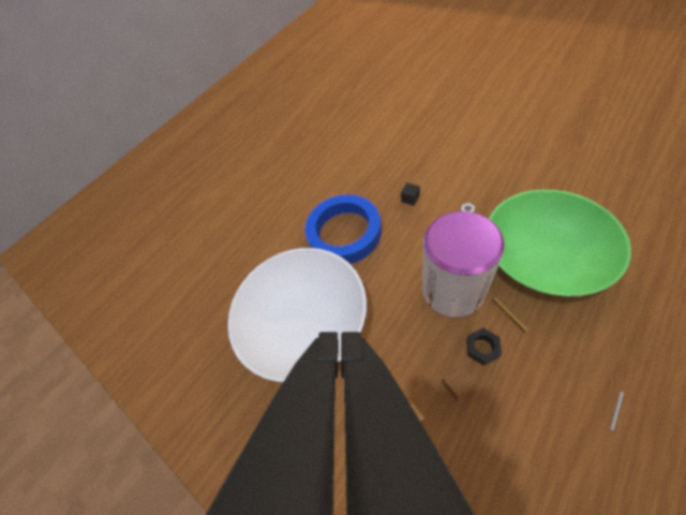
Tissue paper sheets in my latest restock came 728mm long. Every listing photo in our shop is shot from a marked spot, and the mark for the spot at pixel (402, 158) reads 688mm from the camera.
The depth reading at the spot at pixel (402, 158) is 688mm.
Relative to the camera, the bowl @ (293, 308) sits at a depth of 546mm.
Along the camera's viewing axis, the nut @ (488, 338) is 459mm out.
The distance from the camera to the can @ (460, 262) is 388mm.
